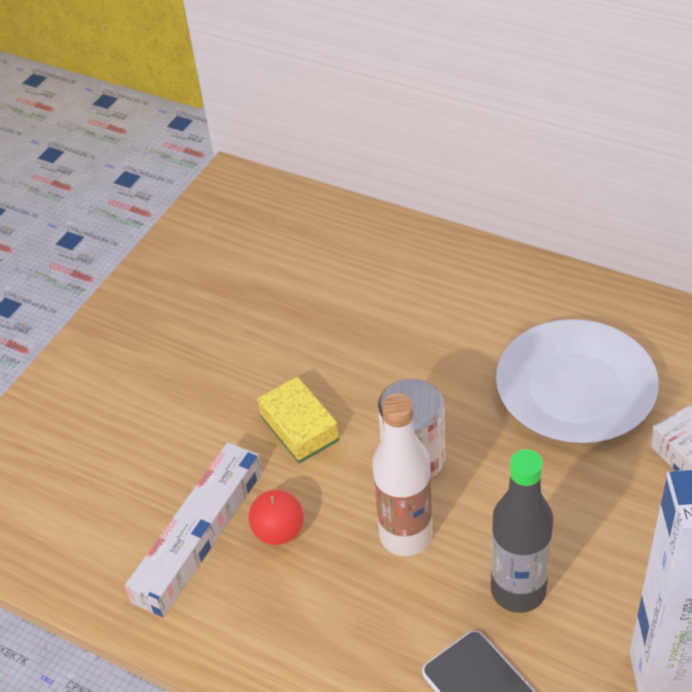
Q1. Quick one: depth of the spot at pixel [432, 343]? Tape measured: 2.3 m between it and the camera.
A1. 2.3 m.

